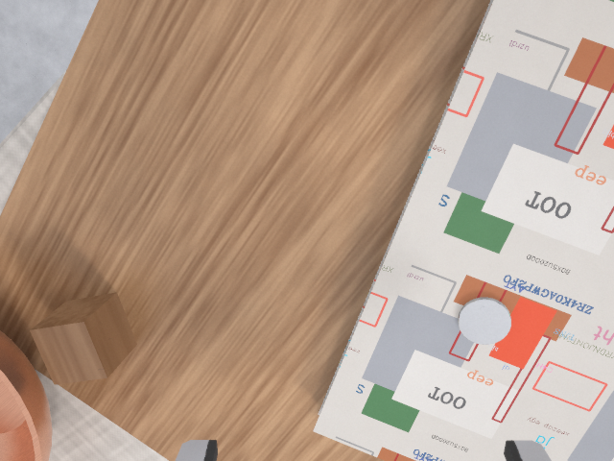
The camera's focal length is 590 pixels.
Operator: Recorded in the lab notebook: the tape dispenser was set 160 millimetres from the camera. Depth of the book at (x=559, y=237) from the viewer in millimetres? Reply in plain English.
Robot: That's 194 millimetres.
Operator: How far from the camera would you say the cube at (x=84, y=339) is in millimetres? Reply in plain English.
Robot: The depth is 231 millimetres.
